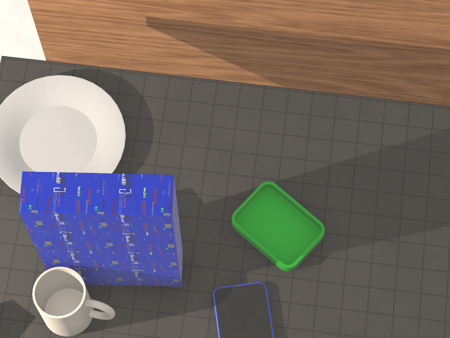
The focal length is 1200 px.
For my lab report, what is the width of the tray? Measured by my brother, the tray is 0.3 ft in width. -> 0.3 ft
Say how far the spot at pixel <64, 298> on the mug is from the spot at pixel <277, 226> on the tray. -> Around 0.8 ft
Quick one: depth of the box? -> Around 3.7 ft
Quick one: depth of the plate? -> Around 4.5 ft
